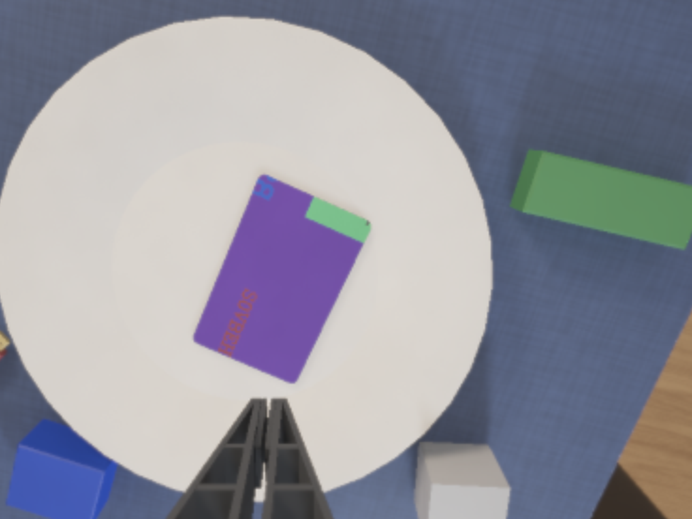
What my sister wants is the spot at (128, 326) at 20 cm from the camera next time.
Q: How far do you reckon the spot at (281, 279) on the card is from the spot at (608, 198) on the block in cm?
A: About 13.8 cm, straight-line.
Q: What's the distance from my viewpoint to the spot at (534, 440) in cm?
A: The camera is 27.2 cm from the spot at (534, 440).
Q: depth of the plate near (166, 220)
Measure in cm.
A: Its depth is about 23.7 cm.
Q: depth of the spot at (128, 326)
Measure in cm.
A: 24.7 cm or so.
